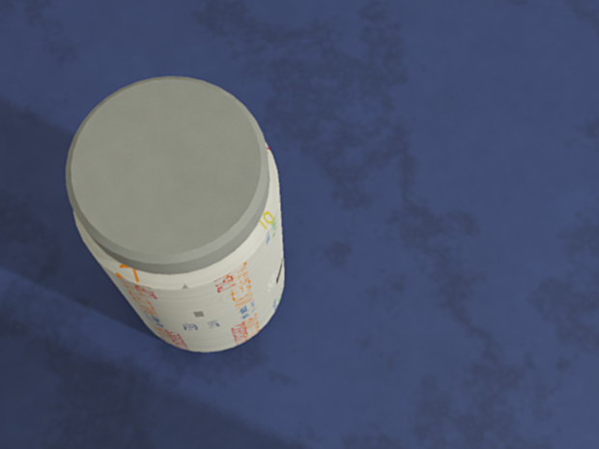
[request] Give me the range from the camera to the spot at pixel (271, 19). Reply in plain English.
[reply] The range from the camera to the spot at pixel (271, 19) is 0.405 m.
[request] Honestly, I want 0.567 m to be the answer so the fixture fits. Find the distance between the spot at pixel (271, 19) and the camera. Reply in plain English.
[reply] The z-distance from the camera to the spot at pixel (271, 19) is 0.405 m.
